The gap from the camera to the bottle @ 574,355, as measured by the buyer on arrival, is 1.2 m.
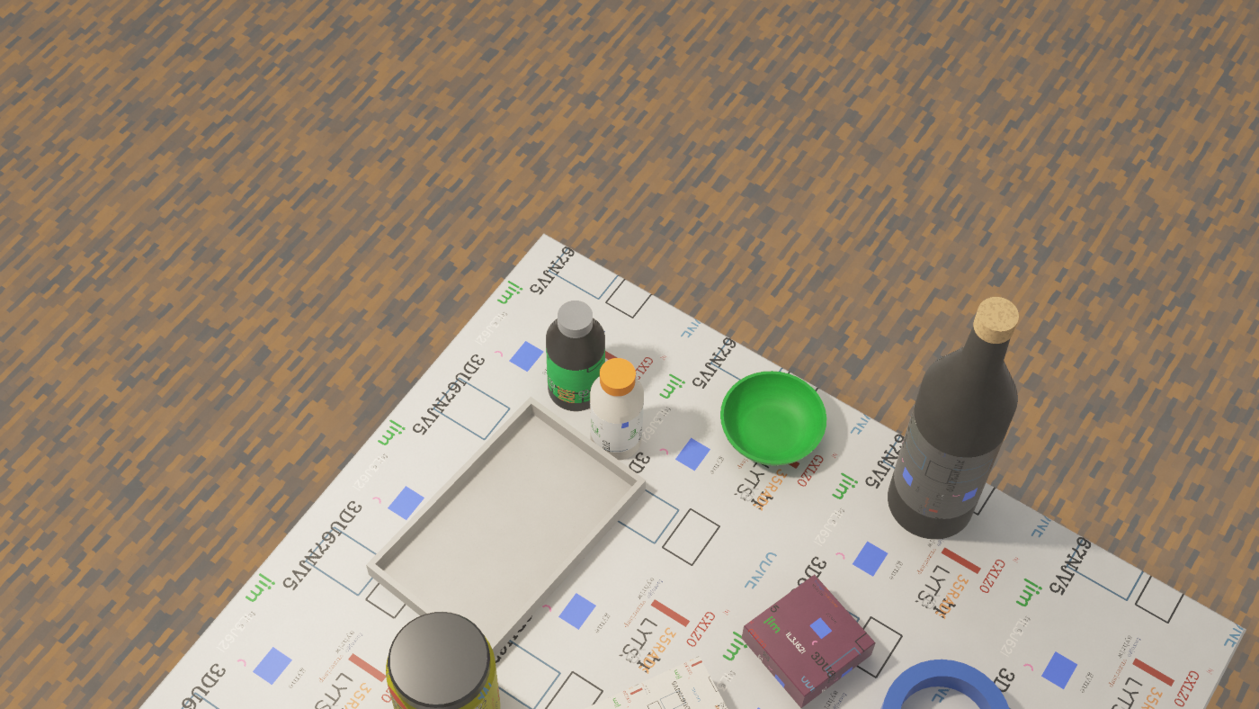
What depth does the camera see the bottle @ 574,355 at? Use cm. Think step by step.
Depth ≈ 120.0 cm (as stated)
There's nothing to calculate: the depth is 120.0 cm.
